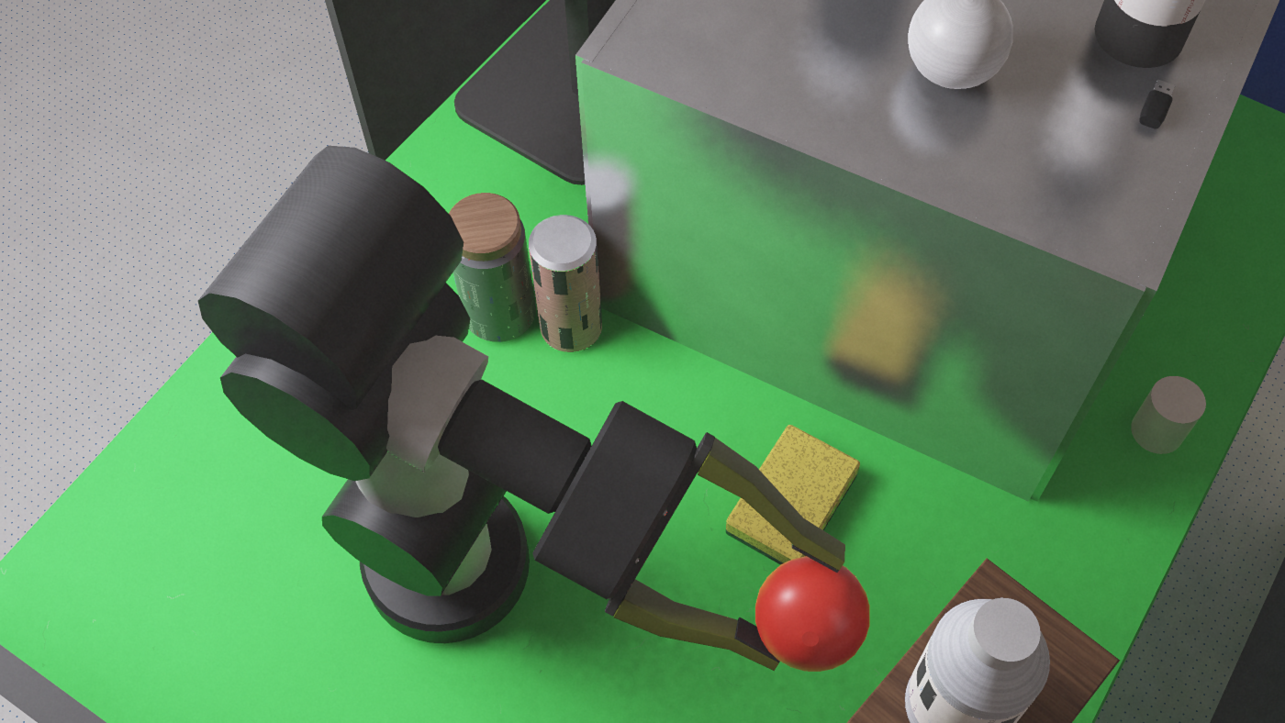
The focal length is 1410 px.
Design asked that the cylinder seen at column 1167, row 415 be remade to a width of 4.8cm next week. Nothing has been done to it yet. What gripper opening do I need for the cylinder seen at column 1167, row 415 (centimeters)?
4.1cm
